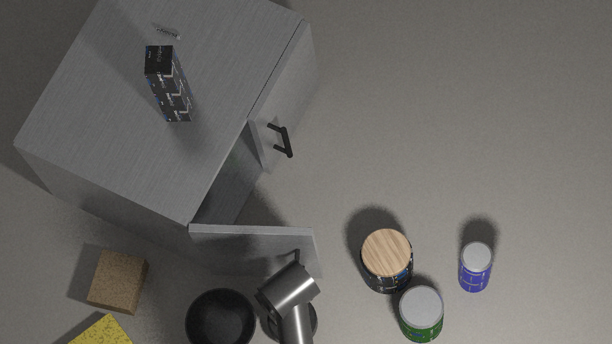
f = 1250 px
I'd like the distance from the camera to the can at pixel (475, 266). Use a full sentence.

The distance between the lens and the can at pixel (475, 266) is 6.7 feet.

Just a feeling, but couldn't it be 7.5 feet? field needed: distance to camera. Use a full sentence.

Measured from the camera, the can at pixel (475, 266) is 6.7 feet away.

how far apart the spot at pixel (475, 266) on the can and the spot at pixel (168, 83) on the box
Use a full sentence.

The spot at pixel (475, 266) on the can and the spot at pixel (168, 83) on the box are 1.9 feet apart.

